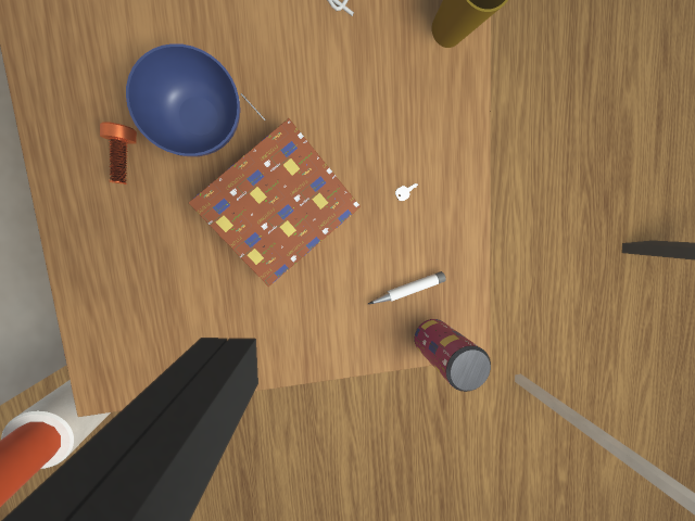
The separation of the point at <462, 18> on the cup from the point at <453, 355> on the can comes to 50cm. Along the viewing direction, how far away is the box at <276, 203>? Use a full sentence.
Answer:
The camera depth at the box at <276, 203> is 44.3cm.
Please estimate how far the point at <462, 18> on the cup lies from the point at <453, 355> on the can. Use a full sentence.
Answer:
The straight-line distance between the point at <462, 18> on the cup and the point at <453, 355> on the can is 50cm.
